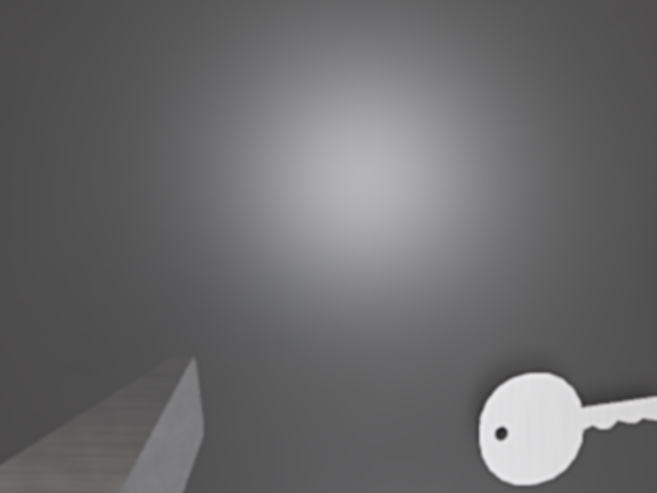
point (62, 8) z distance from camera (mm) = 147
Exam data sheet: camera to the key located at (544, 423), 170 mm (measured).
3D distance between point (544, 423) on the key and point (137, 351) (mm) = 98
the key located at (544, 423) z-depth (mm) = 170
